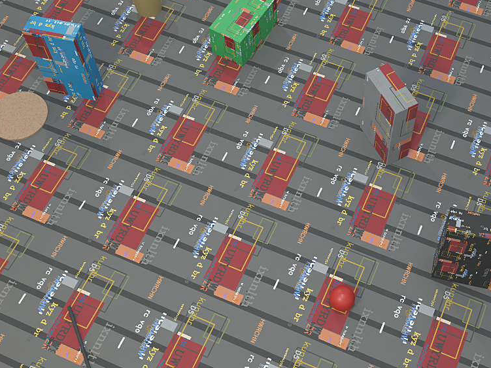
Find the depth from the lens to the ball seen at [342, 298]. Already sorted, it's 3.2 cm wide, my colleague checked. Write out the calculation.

Physical size ≈ 3.2 cm (from the question)
Opposite edges: (329, 298), (354, 298)
Size in pixels = 354 - 329 = 25 px
Focal length ≈ 810 px
Depth = focal length × physical size / size in pixels = 810 × 3.2 / 25 = 103.7 cm
